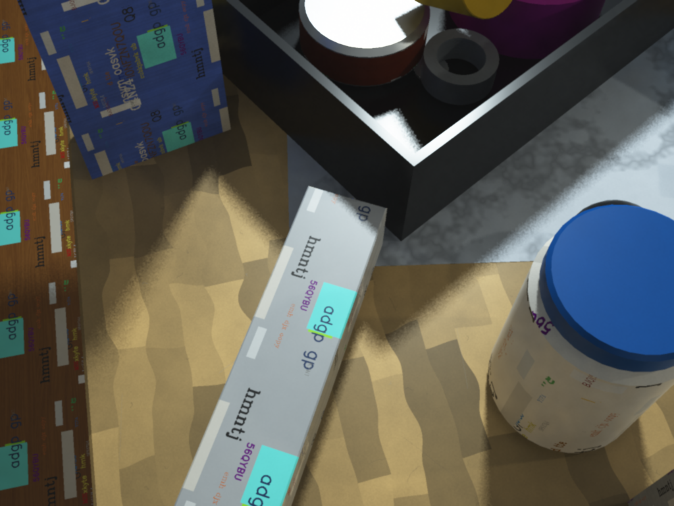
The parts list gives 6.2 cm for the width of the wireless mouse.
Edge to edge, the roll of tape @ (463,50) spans 5 cm.
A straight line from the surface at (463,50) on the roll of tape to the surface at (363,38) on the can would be 7 cm long.
